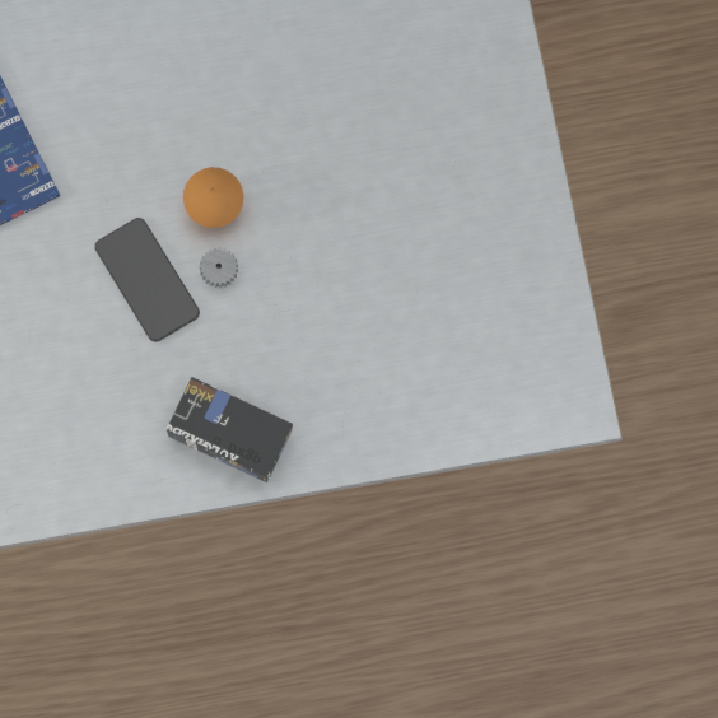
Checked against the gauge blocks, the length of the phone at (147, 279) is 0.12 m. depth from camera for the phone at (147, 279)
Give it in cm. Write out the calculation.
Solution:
Physical size = 12.0 cm, as given
Edges: (117, 230), (178, 330)
Apparent size = sqrt((178 - 117)**2 + (330 - 230)**2) = 117 px
Focal length ~ 1920 px
Distance from the camera = focal length * physical size / apparent size = 1920 * 12.0 / 117 = 196.9 cm
